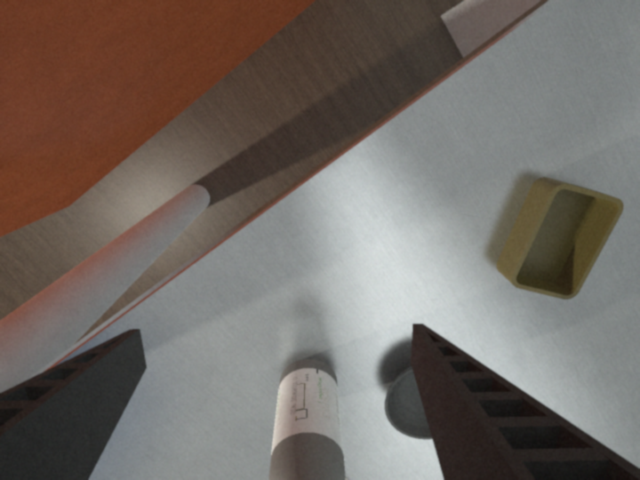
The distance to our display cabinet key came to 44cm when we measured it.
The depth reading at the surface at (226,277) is 37cm.
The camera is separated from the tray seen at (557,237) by 36cm.
